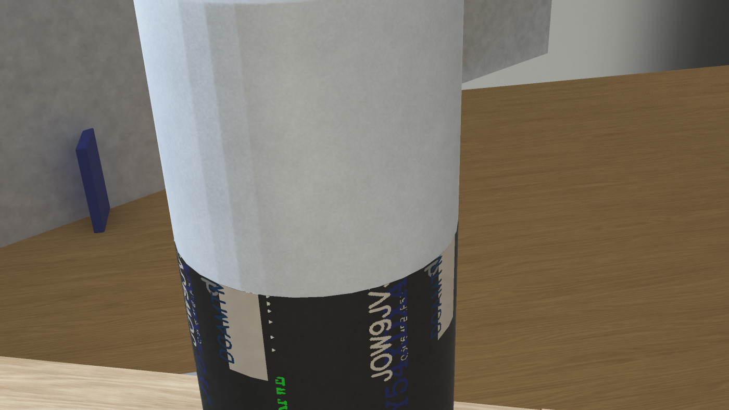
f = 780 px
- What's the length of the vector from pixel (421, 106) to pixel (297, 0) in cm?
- Approximately 4.3 centimeters.
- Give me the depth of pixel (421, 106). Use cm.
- Approximately 19.4 centimeters.
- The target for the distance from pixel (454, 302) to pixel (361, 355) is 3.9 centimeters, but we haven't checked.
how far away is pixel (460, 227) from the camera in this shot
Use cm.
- Approximately 340.5 centimeters.
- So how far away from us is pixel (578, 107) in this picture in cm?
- Approximately 462.4 centimeters.
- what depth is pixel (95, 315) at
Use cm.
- Approximately 291.3 centimeters.
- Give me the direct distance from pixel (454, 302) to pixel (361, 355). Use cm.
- Approximately 4.2 centimeters.
